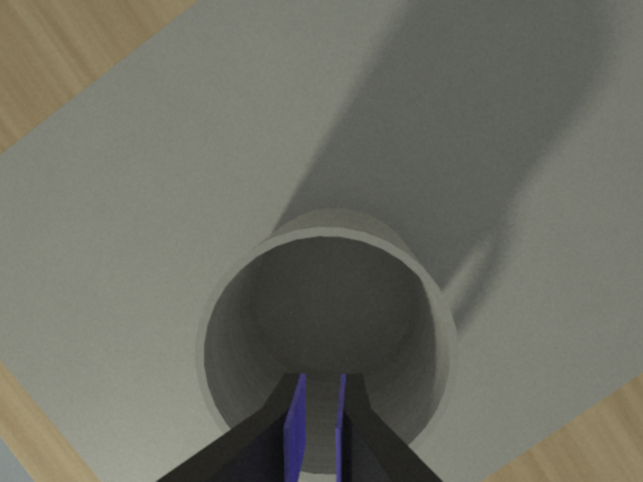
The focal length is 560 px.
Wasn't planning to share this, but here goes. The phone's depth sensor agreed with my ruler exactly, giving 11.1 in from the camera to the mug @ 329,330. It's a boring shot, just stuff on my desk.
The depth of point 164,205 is 11.1 in.
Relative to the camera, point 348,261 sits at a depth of 10.9 in.
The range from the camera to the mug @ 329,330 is 11.1 in.
